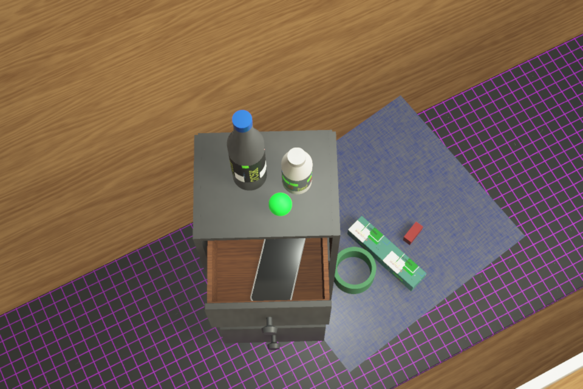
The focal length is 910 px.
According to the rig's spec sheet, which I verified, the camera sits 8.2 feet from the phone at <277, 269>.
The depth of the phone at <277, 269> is 8.2 feet.
